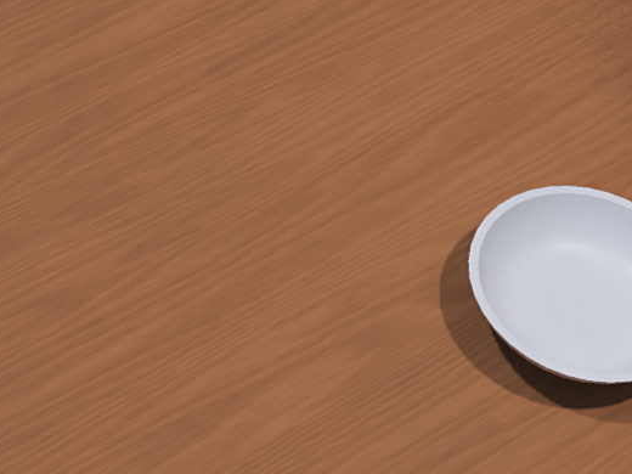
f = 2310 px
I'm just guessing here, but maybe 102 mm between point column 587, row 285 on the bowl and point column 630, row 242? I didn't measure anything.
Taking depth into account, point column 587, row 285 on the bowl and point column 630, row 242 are 21 mm apart.
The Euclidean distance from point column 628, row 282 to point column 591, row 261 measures 14 mm.
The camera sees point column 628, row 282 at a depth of 749 mm.
